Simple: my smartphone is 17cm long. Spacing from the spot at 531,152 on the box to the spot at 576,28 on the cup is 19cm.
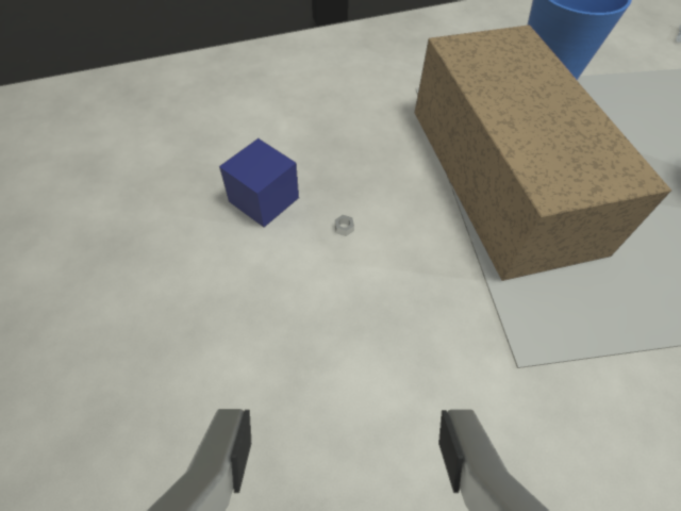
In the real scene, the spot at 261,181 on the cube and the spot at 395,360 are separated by 18cm, point to point.
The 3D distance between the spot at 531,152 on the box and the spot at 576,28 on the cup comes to 19cm.
